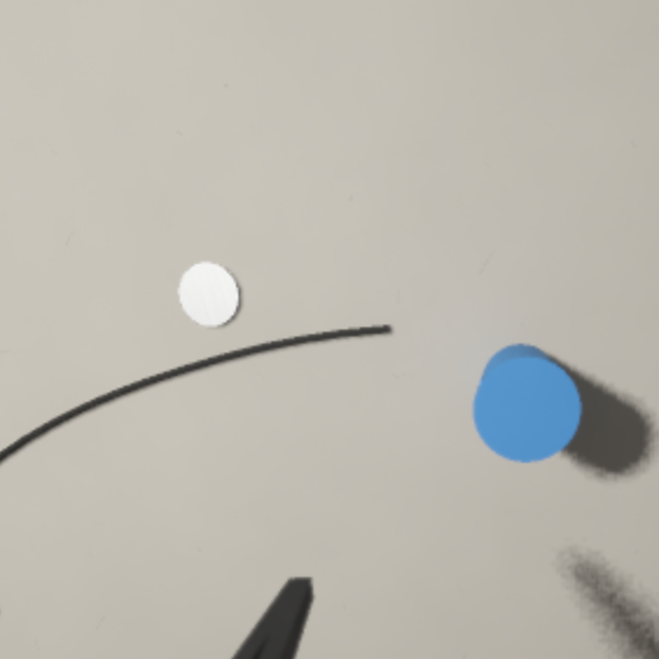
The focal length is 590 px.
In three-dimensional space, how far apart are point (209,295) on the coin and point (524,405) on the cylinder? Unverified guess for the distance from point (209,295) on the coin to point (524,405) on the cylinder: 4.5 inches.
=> 5.8 inches
